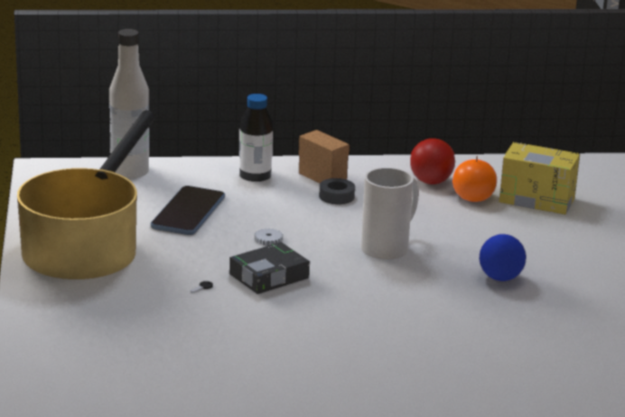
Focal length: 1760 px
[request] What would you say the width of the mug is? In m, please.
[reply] I'd estimate 0.07 m.
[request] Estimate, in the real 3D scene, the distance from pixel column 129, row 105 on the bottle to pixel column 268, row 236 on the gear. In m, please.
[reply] 0.32 m or so.
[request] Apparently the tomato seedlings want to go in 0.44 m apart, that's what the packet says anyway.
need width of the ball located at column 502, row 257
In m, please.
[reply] I'd put it at 0.06 m.
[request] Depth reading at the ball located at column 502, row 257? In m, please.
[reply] I'd estimate 2.46 m.
